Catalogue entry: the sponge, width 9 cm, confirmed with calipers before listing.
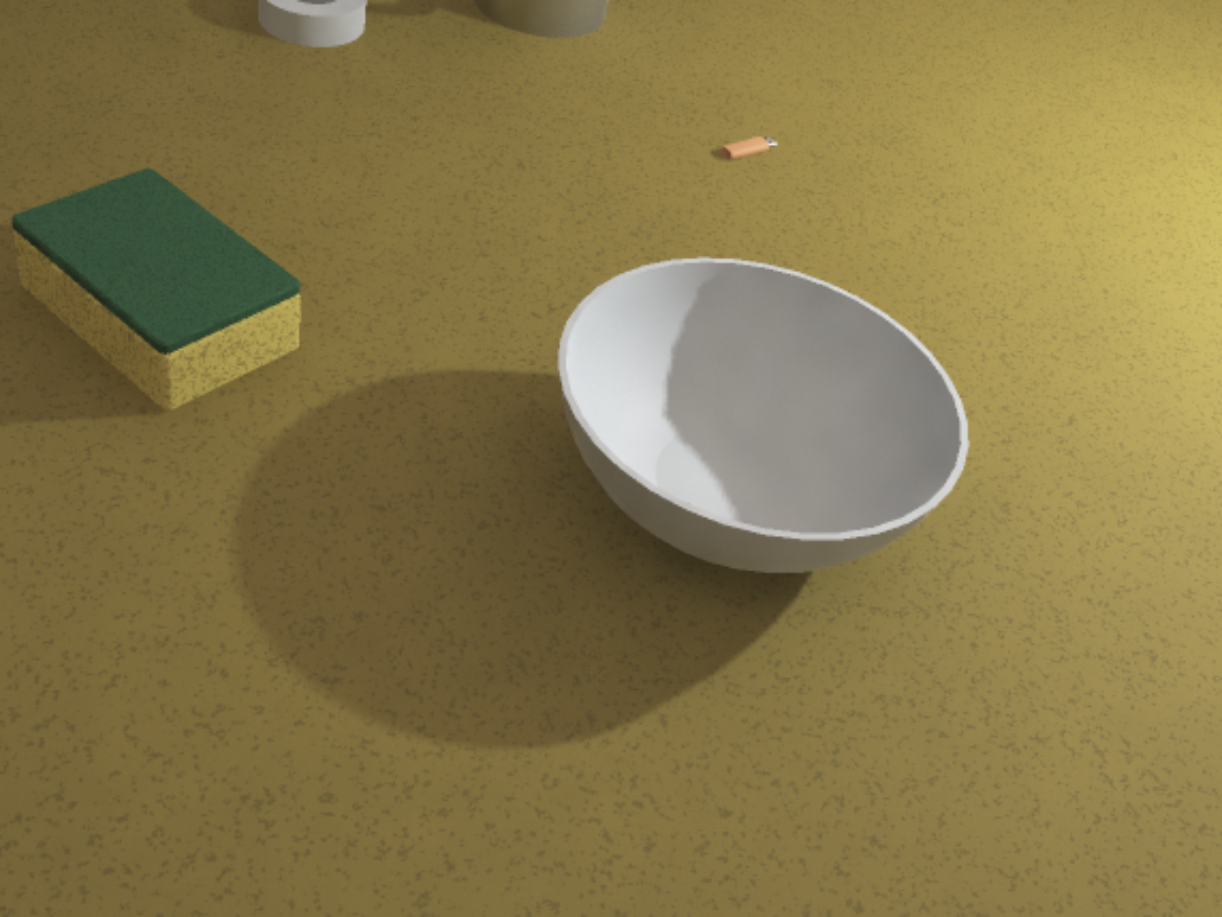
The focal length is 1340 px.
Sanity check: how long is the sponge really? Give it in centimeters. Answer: 13 cm
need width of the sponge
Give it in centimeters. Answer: 9 cm
